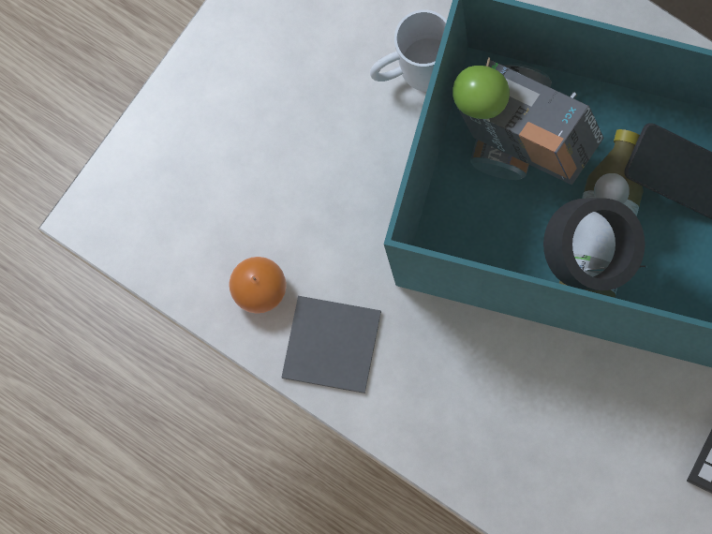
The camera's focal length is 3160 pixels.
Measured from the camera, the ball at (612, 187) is 3.5 m away.
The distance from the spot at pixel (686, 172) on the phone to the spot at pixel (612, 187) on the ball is 0.1 m.
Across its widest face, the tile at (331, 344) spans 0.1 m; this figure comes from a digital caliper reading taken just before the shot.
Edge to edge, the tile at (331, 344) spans 0.1 m.
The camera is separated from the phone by 3.7 m.
